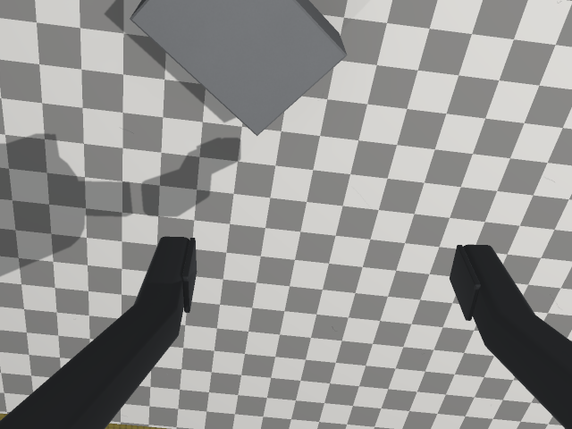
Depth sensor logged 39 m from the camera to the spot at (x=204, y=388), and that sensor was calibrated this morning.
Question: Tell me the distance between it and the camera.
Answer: It looks closer to 39 centimeters, so I'd double-check that 39 m.

